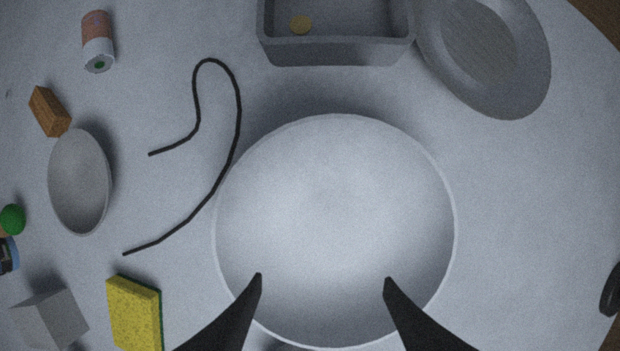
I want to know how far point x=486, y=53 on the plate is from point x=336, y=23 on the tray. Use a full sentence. Point x=486, y=53 on the plate and point x=336, y=23 on the tray are 139 mm apart.
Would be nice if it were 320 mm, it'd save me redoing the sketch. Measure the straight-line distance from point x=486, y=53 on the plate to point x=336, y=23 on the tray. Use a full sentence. Measured point to point, point x=486, y=53 on the plate and point x=336, y=23 on the tray are 139 mm apart.
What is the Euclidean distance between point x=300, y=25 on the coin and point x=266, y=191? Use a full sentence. From point x=300, y=25 on the coin to point x=266, y=191 it is 136 mm.
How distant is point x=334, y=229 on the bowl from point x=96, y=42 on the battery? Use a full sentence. The straight-line distance between point x=96, y=42 on the battery and point x=334, y=229 on the bowl is 276 mm.
